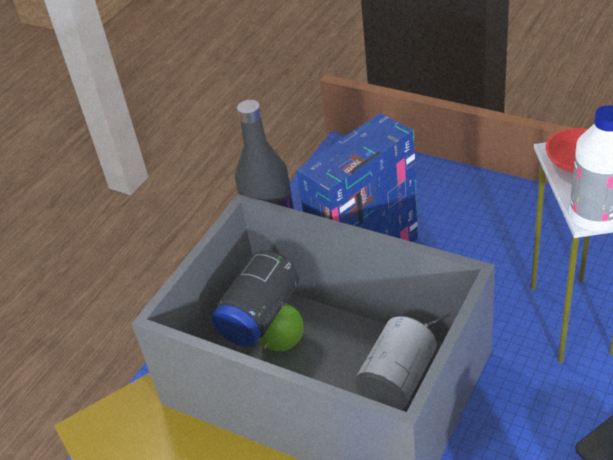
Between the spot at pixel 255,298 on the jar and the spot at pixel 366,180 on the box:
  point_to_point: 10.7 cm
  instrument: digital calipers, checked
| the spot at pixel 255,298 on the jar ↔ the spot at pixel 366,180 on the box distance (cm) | 10.7 |
